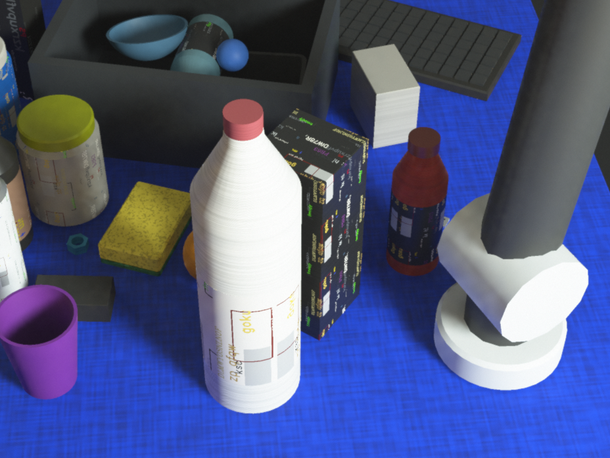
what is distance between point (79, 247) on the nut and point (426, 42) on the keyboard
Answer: 51 cm
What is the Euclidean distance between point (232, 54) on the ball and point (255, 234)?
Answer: 41.6 cm
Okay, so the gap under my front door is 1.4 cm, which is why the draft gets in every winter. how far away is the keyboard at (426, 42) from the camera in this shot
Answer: 144.6 cm
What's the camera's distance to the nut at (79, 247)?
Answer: 120.4 cm
